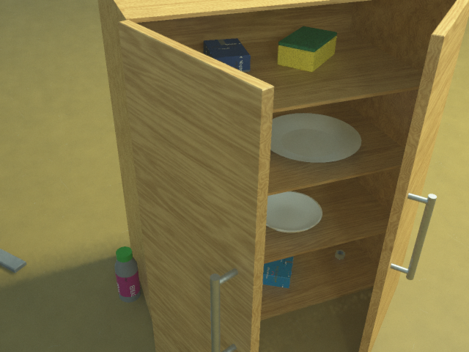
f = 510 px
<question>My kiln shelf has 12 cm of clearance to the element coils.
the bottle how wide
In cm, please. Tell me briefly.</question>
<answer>Roughly 4.1 cm.</answer>
